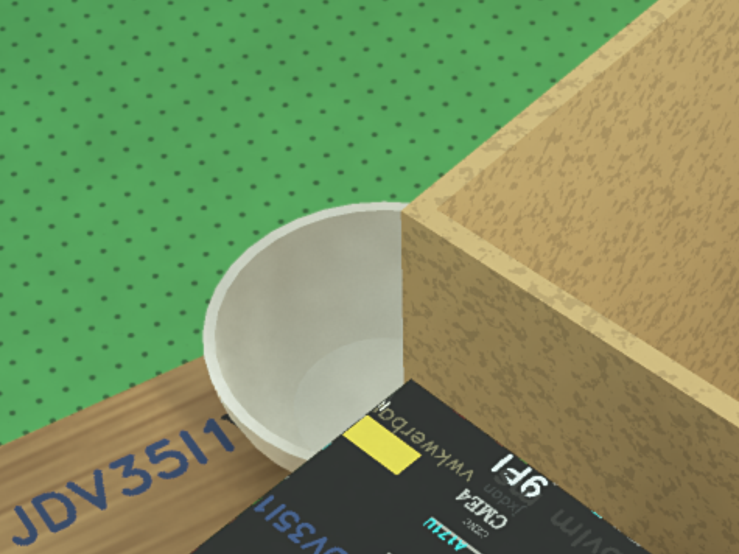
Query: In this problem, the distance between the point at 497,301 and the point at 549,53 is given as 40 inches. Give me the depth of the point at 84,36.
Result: 61 inches
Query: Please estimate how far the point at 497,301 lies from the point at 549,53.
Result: 40 inches
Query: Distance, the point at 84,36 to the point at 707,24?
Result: 39 inches
